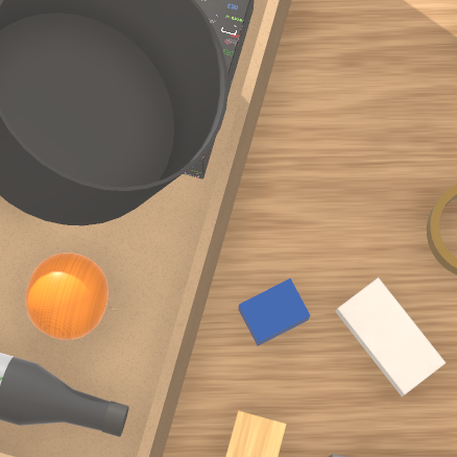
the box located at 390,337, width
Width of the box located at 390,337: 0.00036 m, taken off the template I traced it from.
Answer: 0.00036 m can't be right. It looks like about 0.053 m.
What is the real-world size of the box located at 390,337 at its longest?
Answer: 0.101 m
